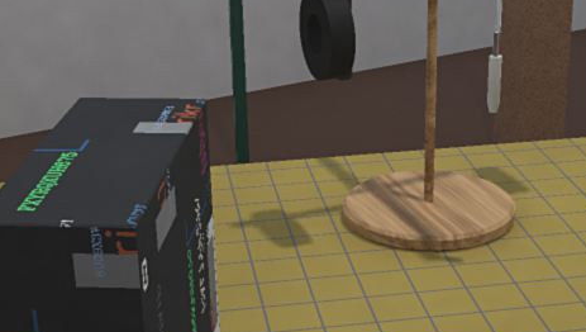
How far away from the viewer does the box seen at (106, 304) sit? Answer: 43.9 cm
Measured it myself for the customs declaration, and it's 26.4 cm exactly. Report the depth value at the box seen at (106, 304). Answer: 26.4 cm
